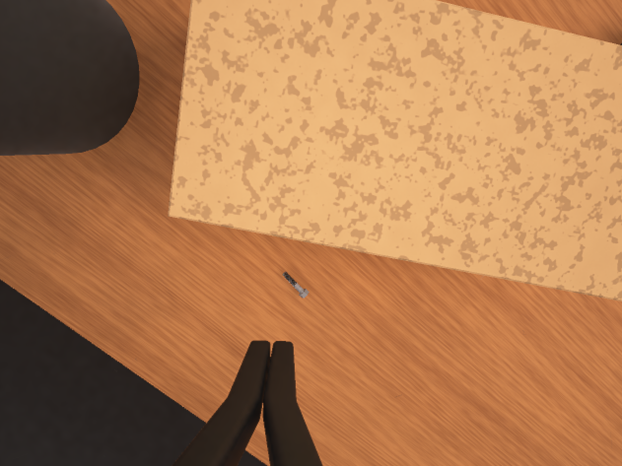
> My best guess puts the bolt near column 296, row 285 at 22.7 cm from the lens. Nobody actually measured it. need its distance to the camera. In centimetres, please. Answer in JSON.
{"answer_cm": 19.6}
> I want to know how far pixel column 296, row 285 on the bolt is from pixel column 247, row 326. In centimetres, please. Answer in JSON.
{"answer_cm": 4}
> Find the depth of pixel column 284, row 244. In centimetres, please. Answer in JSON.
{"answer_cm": 19.4}
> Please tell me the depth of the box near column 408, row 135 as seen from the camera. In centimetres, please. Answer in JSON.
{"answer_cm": 11.1}
